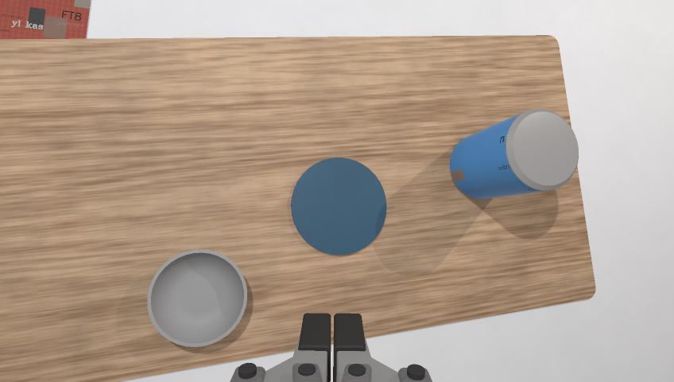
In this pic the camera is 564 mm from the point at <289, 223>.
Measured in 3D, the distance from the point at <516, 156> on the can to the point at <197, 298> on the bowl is 440 mm.
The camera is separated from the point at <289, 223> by 564 mm.
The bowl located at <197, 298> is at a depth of 525 mm.
